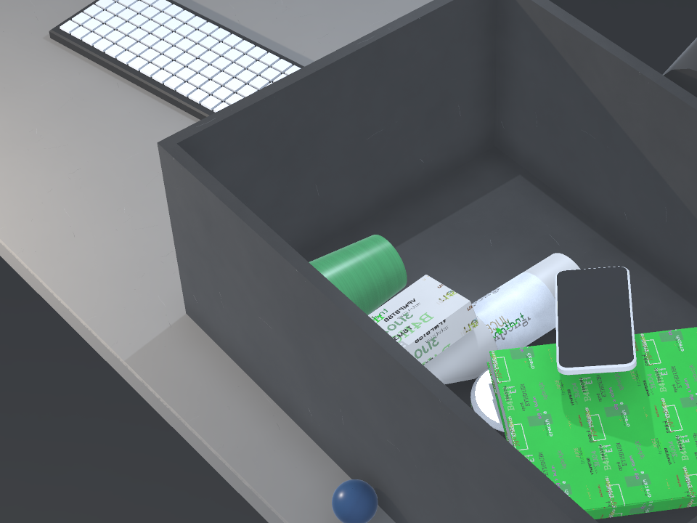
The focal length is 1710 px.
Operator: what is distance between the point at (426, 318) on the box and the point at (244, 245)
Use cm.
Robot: Around 18 cm.
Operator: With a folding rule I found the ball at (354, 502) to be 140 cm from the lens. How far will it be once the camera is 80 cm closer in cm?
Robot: That comes to 60 cm.
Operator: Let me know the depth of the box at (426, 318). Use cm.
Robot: The depth is 147 cm.
